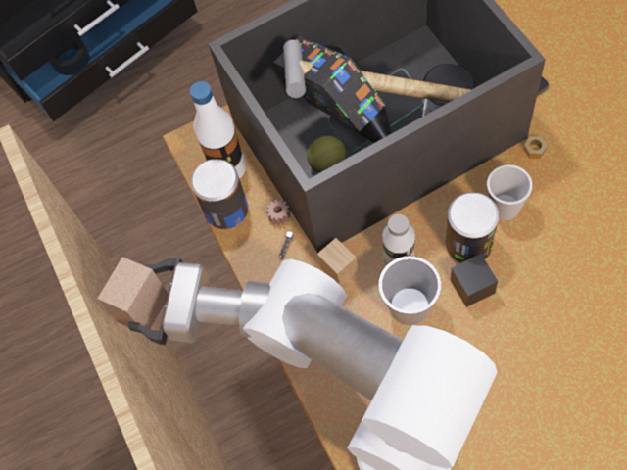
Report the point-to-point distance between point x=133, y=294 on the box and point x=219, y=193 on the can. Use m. 0.2 meters
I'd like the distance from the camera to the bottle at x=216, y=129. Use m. 1.4 meters
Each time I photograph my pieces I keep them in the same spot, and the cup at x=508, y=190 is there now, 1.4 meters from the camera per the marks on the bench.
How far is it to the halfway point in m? 0.7 meters
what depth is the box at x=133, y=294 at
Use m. 1.2 meters
